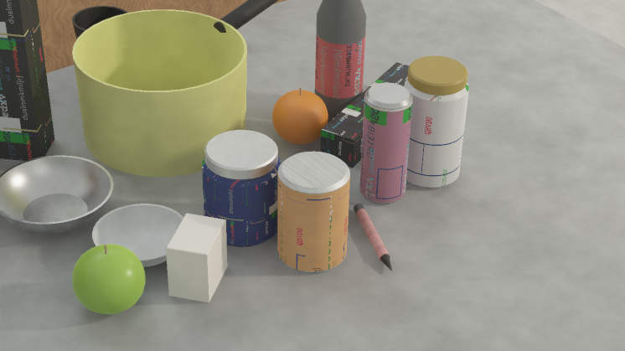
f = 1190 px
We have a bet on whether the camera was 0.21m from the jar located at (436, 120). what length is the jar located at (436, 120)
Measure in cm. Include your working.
Distance from the camera ≈ 136.5 cm
Endpoints: (436, 56), (436, 188)
Size in the image = 188 − 56 = 132 px
True size = distance from the camera × size in the image ÷ focal length = 136.5 × 132 ÷ 1190 = 15.1 cm
